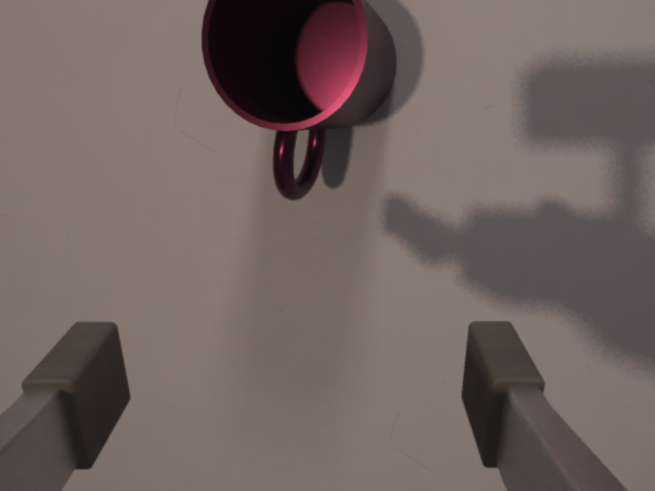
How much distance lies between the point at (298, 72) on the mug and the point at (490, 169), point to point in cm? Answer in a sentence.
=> The distance is about 12.6 centimetres.
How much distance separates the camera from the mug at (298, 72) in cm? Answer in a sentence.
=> That's 31.4 centimetres.
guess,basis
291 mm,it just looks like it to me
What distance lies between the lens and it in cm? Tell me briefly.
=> Estimated at 31.4 centimetres.
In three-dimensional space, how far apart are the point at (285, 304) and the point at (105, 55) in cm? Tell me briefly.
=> Looks like 19.7 centimetres.
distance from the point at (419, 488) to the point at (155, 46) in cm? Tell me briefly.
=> About 33.6 centimetres.
